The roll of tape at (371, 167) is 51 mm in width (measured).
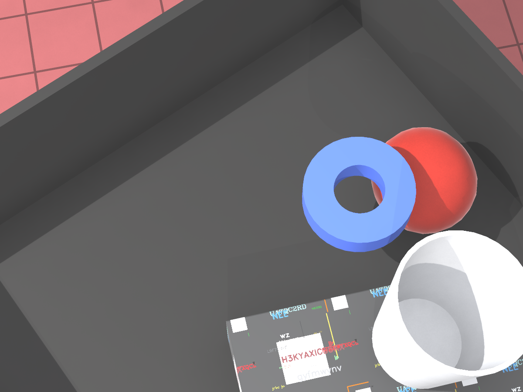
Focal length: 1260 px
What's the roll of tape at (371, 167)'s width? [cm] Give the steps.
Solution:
Real span = 5.1 cm (as stated)
Answer: 5.1 cm
